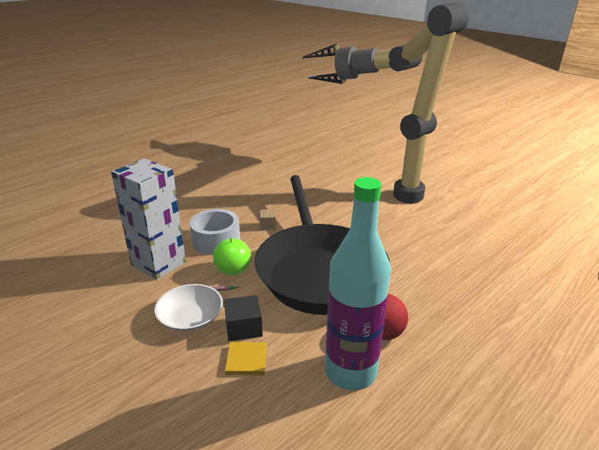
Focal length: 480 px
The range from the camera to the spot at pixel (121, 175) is 31.4 inches.
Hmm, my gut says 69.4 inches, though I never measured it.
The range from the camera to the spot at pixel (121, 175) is 31.4 inches.
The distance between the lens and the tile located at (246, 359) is 27.8 inches.
